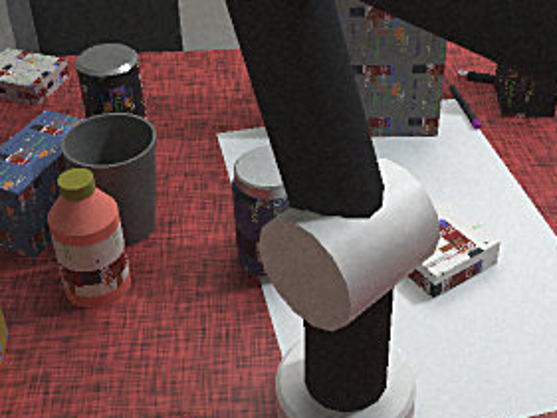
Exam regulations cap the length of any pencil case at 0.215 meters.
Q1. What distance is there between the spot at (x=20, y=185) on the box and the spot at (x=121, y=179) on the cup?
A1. 0.097 meters

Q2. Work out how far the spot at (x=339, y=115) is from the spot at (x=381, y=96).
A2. 0.448 meters

